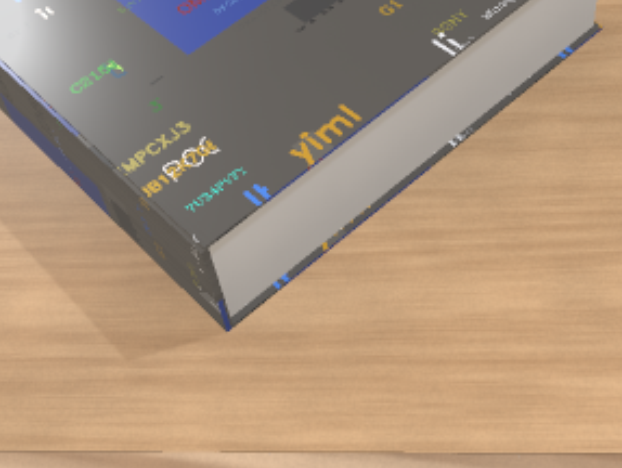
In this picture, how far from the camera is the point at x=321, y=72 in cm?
25 centimetres.

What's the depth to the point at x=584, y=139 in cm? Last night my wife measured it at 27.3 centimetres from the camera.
I'll go with the given 27.3 centimetres.

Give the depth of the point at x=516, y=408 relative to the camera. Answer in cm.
That's 23.2 centimetres.

